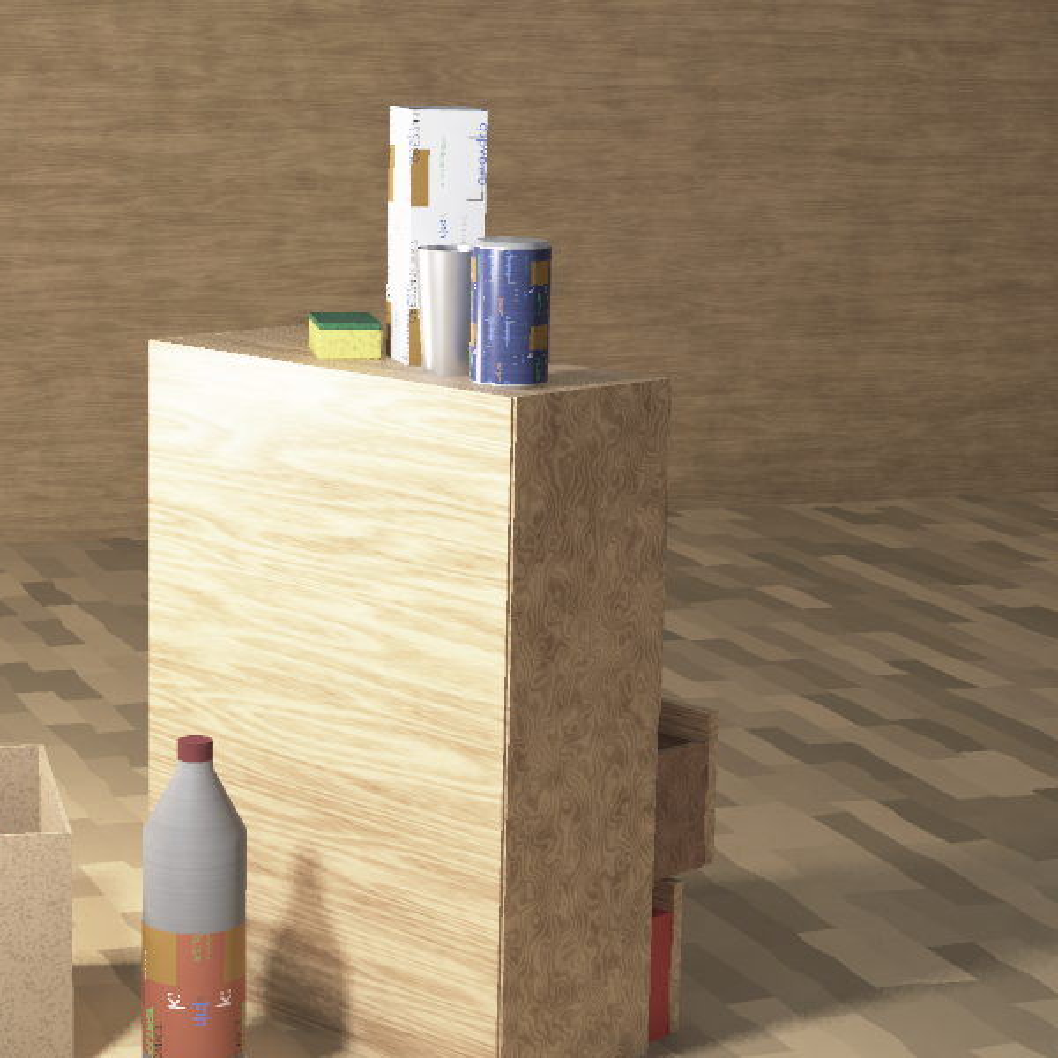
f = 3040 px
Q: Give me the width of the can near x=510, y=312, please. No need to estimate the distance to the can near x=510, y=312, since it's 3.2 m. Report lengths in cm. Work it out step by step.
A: Depth ≈ 320.0 cm (your figure)
Endpoints: (470, 312), (548, 313)
Span in pixels = √((548 - 470)² + (313 - 312)²) = 78 px
Real span = depth · span in pixels / focal length = 320.0 · 78 / 3040 = 8.2 cm
